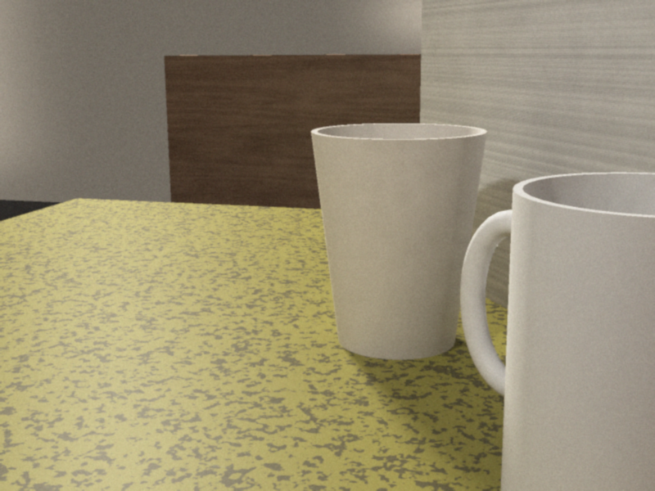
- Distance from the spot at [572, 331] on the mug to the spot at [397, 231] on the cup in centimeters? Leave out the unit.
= 17
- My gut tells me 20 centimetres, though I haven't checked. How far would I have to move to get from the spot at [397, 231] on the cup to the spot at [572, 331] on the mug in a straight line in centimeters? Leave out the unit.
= 17
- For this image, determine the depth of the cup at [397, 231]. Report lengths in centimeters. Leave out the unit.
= 41.9
